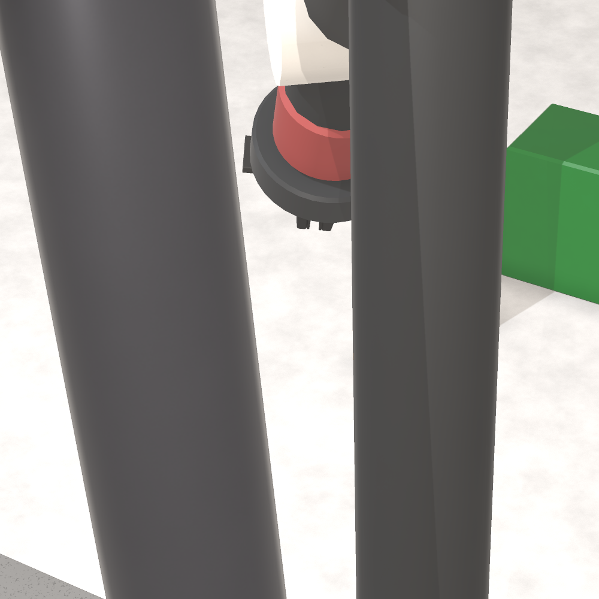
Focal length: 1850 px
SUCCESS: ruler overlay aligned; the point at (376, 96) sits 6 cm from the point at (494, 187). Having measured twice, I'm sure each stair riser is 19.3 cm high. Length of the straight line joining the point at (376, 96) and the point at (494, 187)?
6 cm
